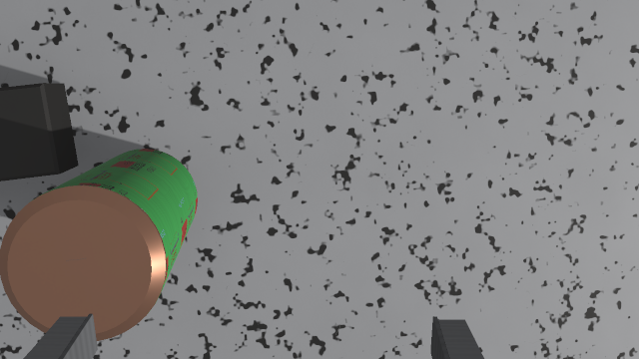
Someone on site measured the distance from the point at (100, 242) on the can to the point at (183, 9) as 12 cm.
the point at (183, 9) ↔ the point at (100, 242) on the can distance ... 12 cm.
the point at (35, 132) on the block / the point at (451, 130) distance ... 16 cm.
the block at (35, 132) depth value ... 22 cm.
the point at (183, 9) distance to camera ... 24 cm.
